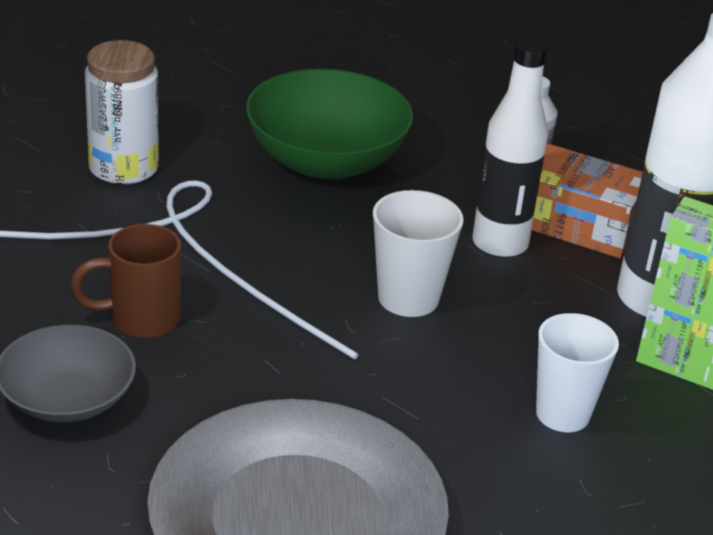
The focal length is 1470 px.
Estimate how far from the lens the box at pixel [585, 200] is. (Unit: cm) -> Somewhere near 153.1 centimetres.
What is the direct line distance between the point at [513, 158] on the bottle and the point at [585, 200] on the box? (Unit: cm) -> Estimated: 11.1 centimetres.
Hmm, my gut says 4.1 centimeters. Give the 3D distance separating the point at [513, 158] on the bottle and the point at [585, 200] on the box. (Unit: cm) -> Close to 11.1 centimetres.
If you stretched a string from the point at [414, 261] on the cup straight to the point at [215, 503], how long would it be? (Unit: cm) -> Just about 31.6 centimetres.
